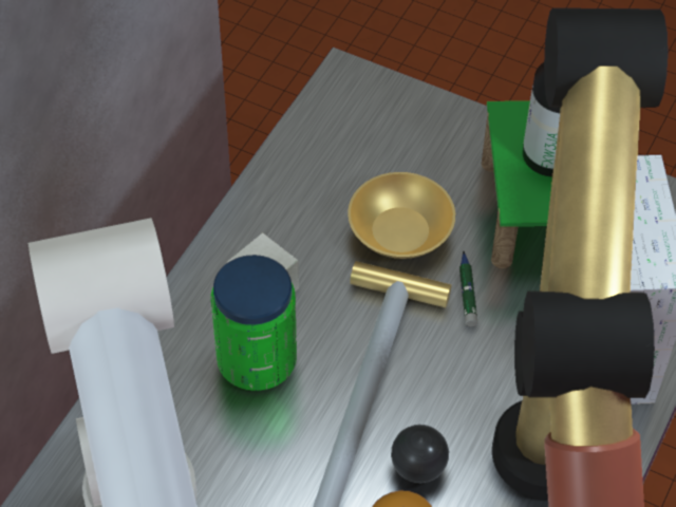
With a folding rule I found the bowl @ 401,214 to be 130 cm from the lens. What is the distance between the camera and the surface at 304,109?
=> About 137.3 cm.
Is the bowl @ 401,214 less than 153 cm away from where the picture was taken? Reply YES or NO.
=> YES.
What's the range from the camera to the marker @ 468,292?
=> About 124.5 cm.
